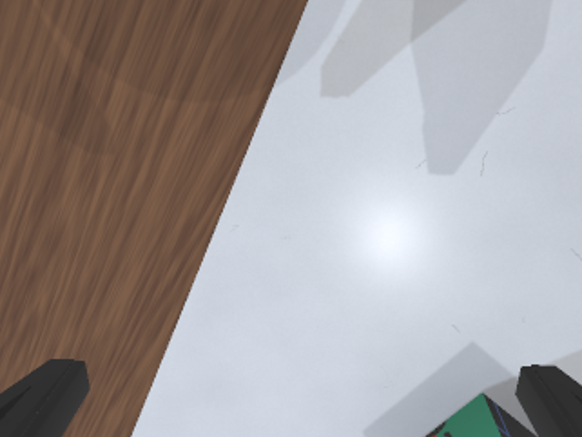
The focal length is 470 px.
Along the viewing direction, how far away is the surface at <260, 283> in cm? 15cm
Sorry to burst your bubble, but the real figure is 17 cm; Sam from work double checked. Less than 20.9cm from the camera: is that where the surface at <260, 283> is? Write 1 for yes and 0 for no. 1
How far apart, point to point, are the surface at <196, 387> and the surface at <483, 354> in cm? 11.1cm
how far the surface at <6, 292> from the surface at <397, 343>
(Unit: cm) 14.7cm
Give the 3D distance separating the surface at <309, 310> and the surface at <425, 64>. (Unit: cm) 9.4cm
